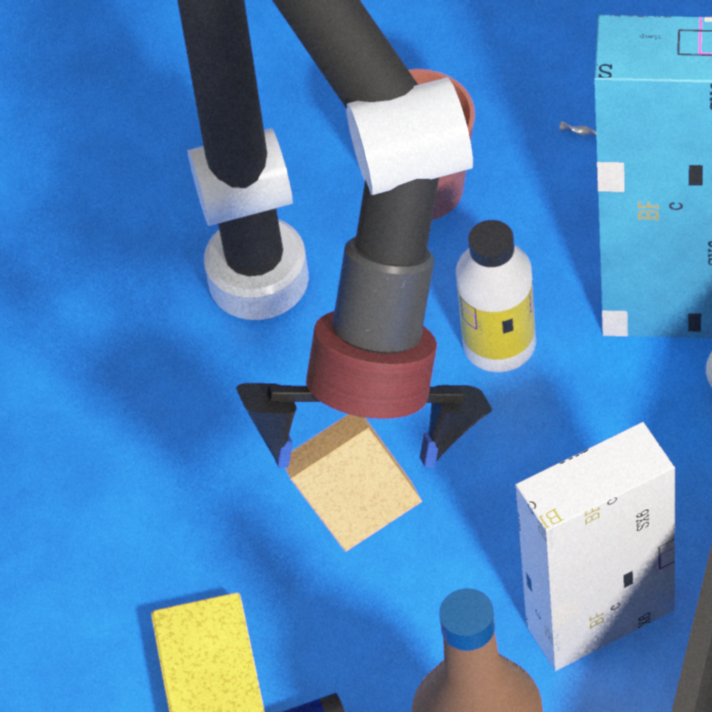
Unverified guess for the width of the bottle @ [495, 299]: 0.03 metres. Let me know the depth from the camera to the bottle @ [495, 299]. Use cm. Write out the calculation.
Physical size ~ 4.9 cm
Edges: (459, 298), (532, 292)
Size in pixels = sqrt((532 - 459)**2 + (298 - 292)**2) = 73 px
Focal length ~ 3310 px
Distance = focal length * physical size / size in pixels = 3310 * 4.9 / 73 = 222.2 cm
